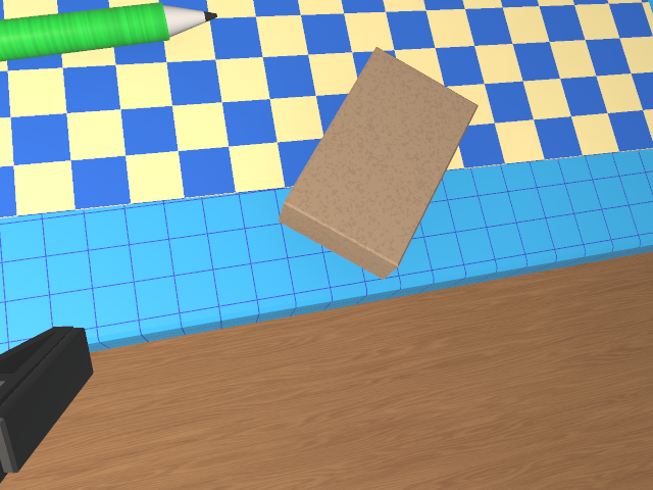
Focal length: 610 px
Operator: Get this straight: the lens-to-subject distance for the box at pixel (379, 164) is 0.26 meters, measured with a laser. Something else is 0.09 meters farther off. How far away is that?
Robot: 0.35 meters
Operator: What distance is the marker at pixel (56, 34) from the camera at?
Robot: 0.265 meters
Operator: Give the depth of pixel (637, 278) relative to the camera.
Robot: 1.046 meters
